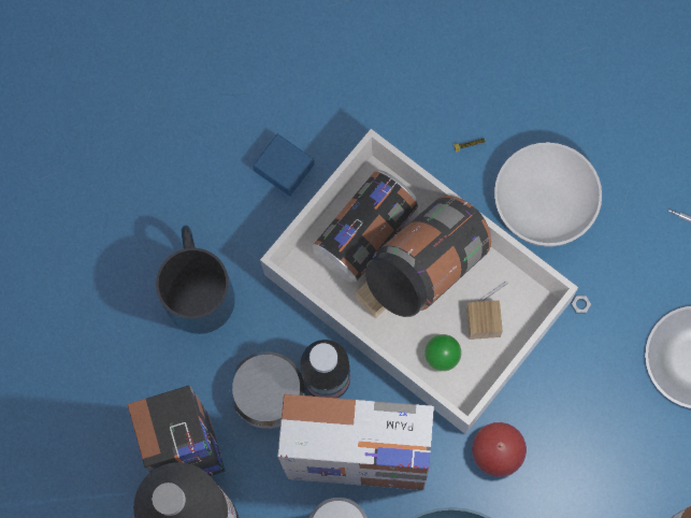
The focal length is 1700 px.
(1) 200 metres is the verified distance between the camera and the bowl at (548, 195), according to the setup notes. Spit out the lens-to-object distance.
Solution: I think there's been a mix-up: it looks like 2.01 metres, not 200 metres.
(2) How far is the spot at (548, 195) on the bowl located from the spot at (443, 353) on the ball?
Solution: My estimate is 0.24 metres.
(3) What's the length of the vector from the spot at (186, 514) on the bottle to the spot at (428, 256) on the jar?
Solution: Somewhere around 0.41 metres.
